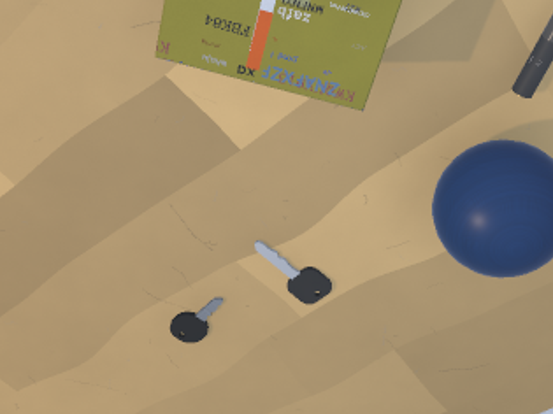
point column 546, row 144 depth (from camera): 15 in
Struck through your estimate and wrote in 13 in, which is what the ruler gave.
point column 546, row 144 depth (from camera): 13 in
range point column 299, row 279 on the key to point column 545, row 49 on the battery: 6 in
